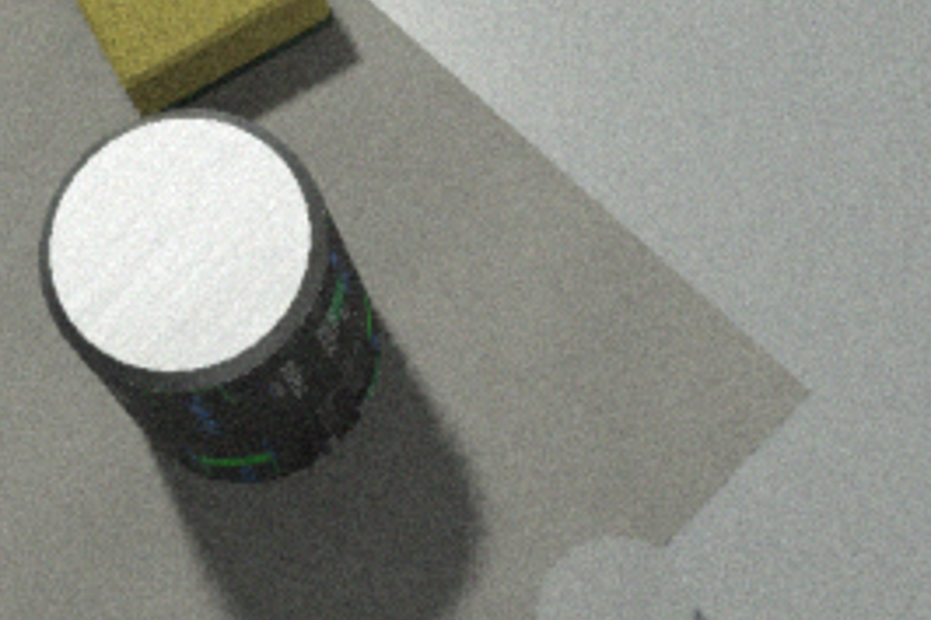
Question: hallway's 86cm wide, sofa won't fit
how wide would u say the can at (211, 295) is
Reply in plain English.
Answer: Somewhere near 6.9cm.

